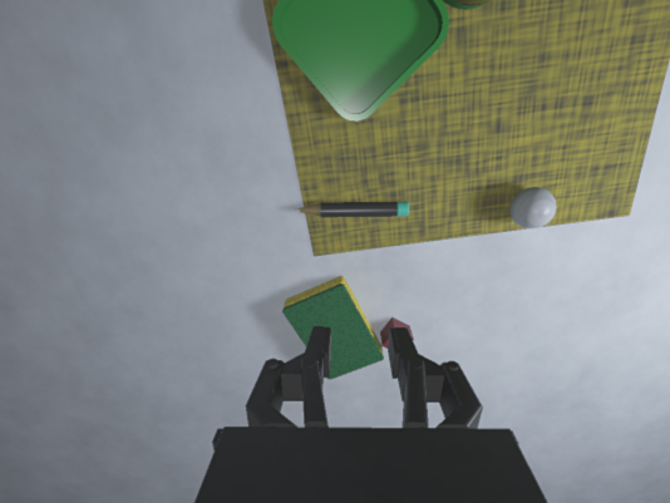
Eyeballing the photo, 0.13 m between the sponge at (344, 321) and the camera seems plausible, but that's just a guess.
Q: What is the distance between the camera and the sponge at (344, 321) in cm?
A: 37.4
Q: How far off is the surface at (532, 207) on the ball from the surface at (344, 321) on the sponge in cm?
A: 21.9
